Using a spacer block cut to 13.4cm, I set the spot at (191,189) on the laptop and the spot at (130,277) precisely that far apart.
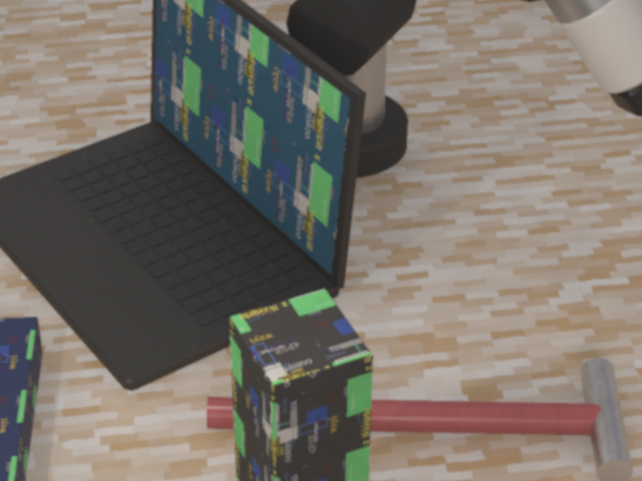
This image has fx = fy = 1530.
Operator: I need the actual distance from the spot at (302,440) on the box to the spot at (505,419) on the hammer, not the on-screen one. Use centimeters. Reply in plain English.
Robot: Straight line: 24.9 cm.
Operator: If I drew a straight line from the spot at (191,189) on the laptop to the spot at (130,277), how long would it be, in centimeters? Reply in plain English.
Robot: 13.4 cm
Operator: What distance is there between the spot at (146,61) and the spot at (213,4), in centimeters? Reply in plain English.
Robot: I get 28.6 cm.
